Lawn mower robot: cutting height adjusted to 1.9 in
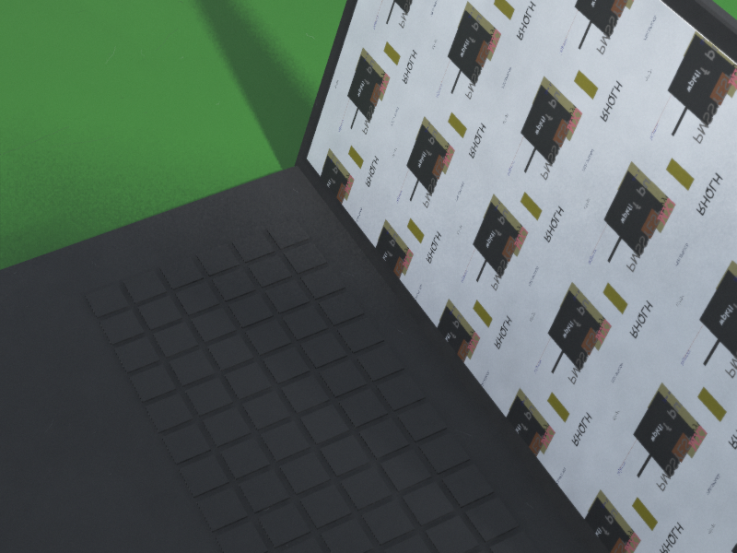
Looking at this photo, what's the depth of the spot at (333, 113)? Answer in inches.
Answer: 26.2 in
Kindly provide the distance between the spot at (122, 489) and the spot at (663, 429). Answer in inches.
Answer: 8.8 in
